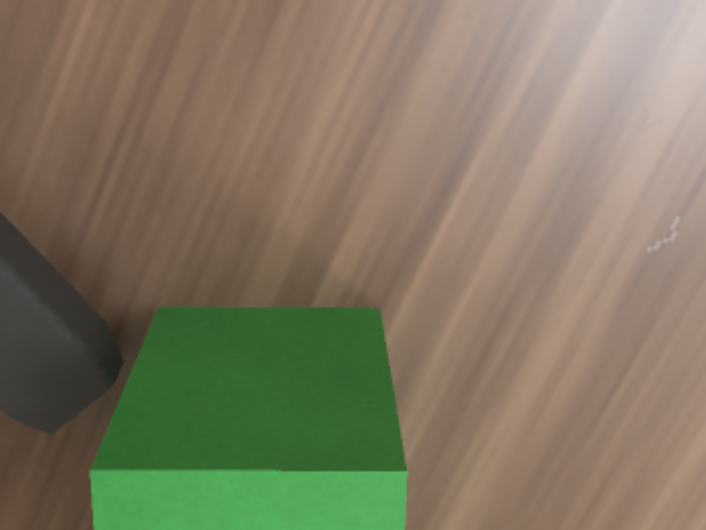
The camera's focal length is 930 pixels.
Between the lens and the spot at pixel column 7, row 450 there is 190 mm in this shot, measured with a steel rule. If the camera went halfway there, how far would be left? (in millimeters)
95 mm
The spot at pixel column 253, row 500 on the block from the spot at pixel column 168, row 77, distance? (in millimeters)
77 mm
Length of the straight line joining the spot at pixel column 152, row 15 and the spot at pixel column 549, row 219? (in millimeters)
82 mm
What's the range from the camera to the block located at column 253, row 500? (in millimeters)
130 mm
